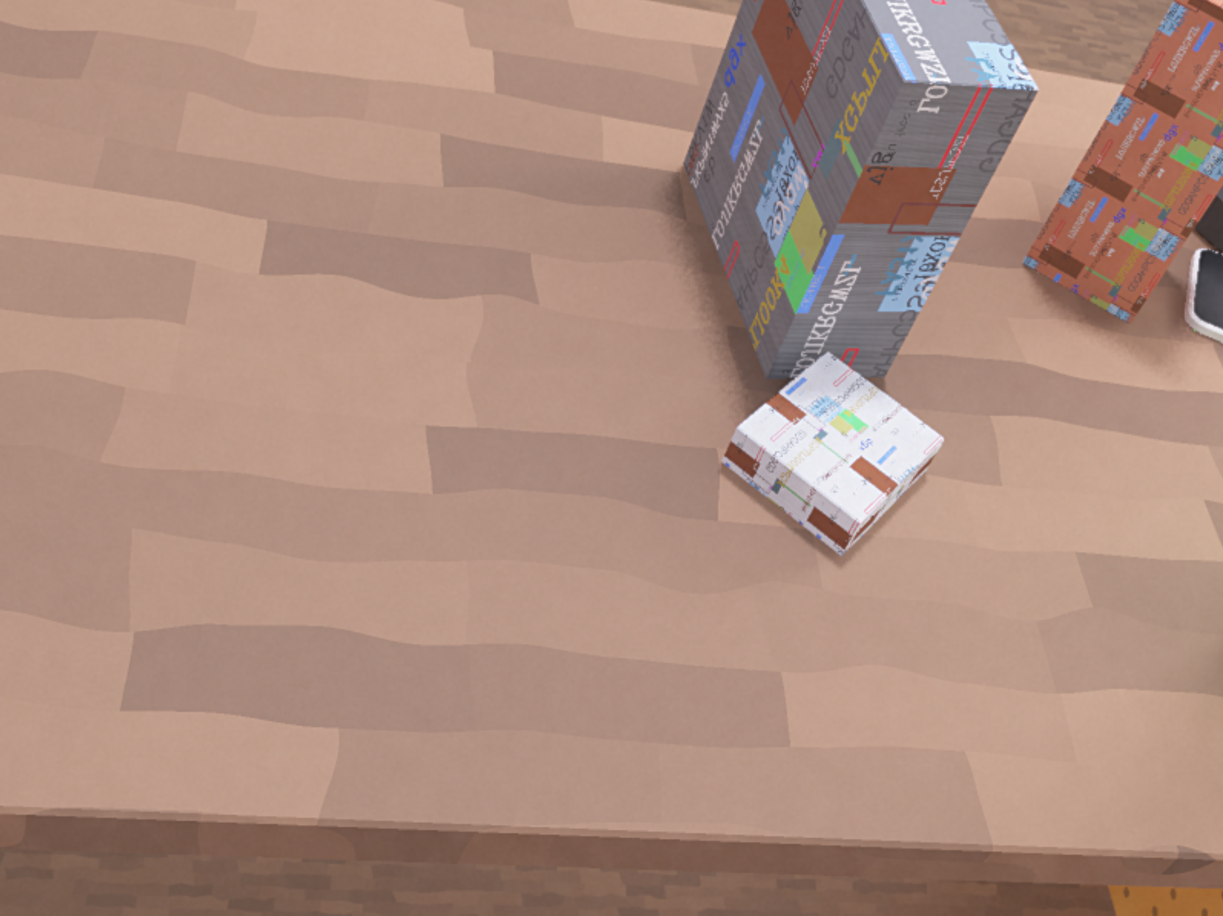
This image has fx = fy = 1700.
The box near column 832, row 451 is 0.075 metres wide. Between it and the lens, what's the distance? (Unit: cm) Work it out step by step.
Real span ≈ 7.5 cm (given)
Edge pixels: (770, 401), (896, 499)
Span in pixels = sqrt((896 - 770)^2 + (499 - 401)^2) = 160 px
Depth = focal length * real span / span in pixels = 1700 * 7.5 / 160 = 79.7 cm
